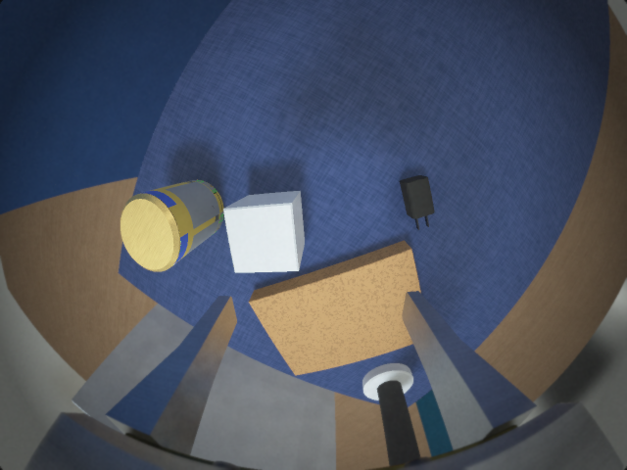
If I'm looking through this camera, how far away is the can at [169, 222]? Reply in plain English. Close to 17.4 cm.
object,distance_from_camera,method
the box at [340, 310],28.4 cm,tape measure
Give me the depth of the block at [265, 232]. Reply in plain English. 20.5 cm.
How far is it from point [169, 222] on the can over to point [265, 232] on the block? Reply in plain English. Straight line: 8.3 cm.
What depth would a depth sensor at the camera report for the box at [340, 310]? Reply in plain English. 28.4 cm from the camera.
